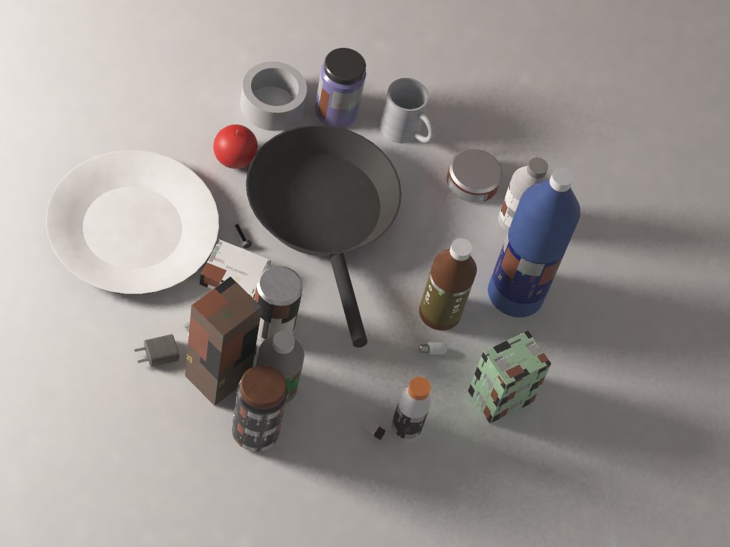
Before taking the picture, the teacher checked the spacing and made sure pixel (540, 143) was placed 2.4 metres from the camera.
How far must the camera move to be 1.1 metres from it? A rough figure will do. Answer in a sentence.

It works out to 1.3 metres.

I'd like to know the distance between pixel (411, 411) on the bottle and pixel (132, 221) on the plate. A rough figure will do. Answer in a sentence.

Between pixel (411, 411) on the bottle and pixel (132, 221) on the plate, the distance is 0.5 metres.

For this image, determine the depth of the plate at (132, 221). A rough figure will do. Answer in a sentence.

The plate at (132, 221) sits 2.2 metres from the camera.

